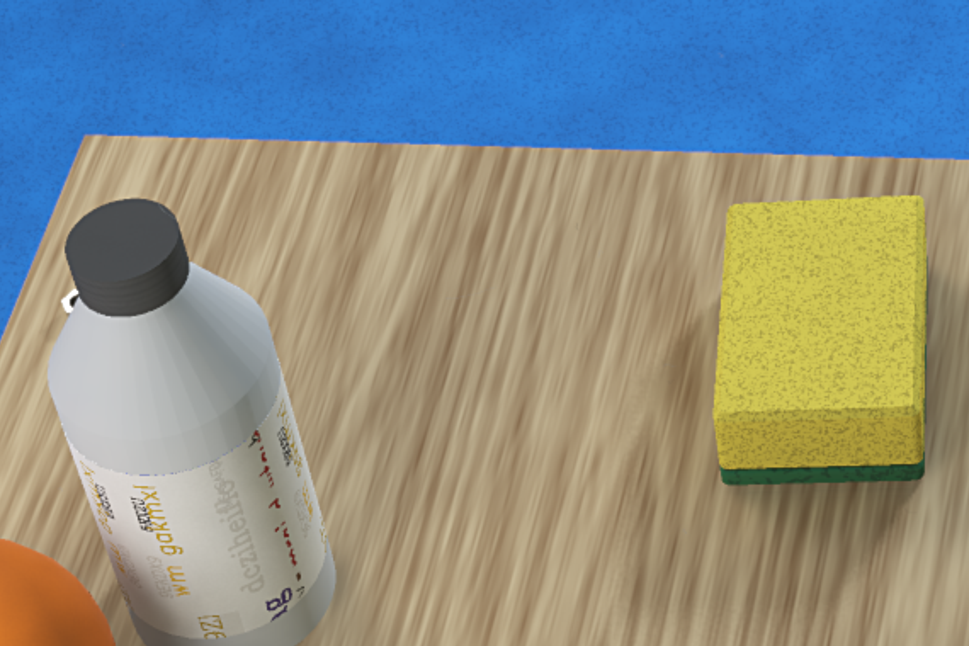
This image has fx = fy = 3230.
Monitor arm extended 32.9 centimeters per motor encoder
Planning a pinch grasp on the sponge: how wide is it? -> 5.7 centimeters or so.
